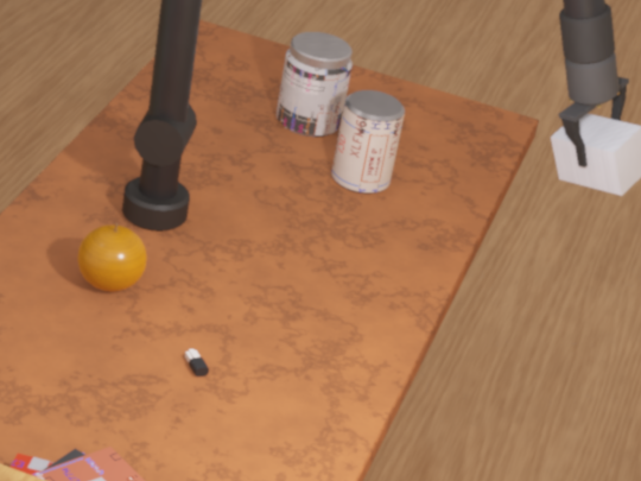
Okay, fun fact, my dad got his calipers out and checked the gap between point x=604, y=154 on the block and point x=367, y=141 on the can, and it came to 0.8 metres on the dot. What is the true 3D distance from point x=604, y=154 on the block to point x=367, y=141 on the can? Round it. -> 0.8 metres
